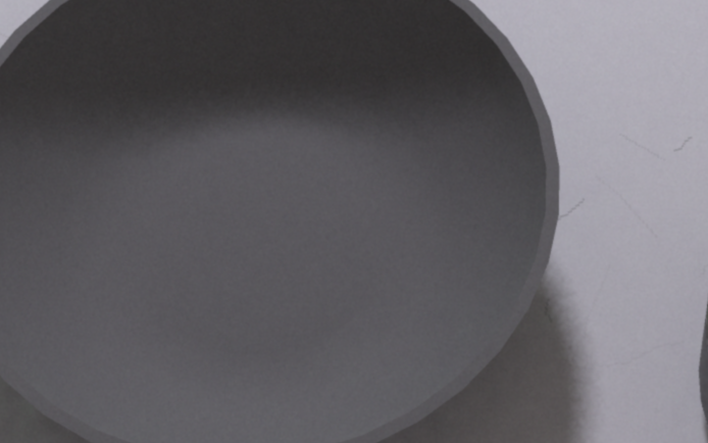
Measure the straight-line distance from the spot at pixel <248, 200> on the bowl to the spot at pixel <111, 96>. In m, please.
around 0.041 meters

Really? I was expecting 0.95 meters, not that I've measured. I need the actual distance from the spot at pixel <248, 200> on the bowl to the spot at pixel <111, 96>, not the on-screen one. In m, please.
around 0.041 meters

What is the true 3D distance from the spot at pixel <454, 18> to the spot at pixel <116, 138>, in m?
around 0.085 meters

